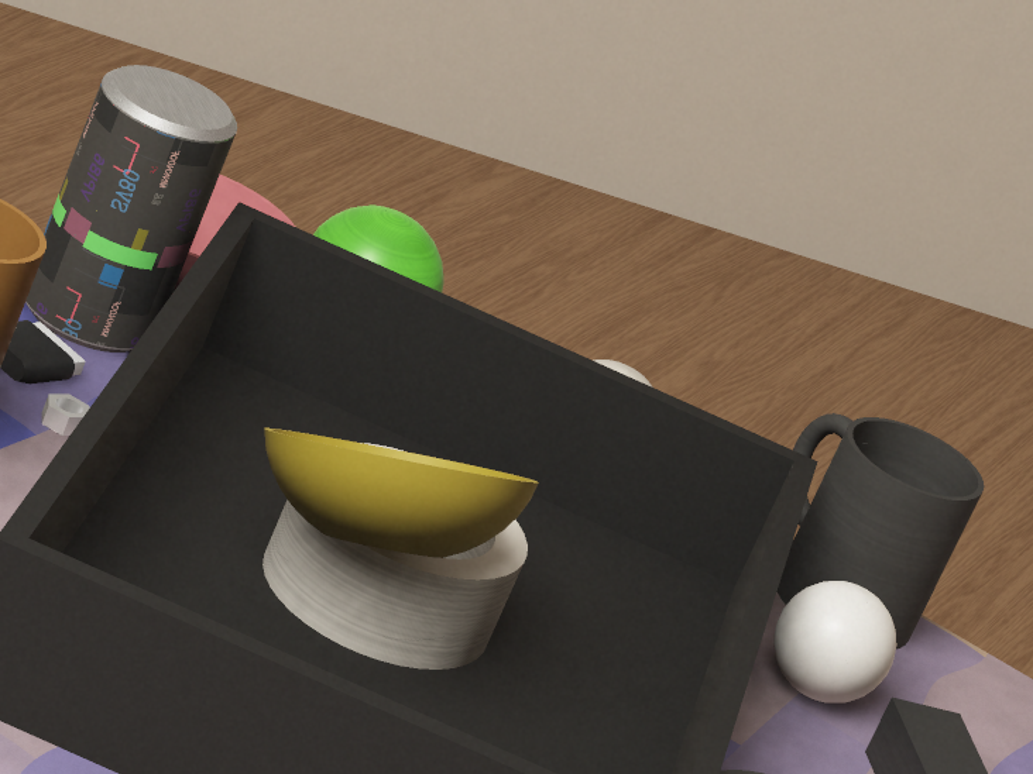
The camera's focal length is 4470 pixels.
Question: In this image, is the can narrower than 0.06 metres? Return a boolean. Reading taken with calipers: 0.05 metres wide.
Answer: true

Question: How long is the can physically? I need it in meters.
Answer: 0.1 metres

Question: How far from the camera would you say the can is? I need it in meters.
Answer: 1.6 metres

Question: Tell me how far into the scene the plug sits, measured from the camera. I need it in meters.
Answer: 1.59 metres

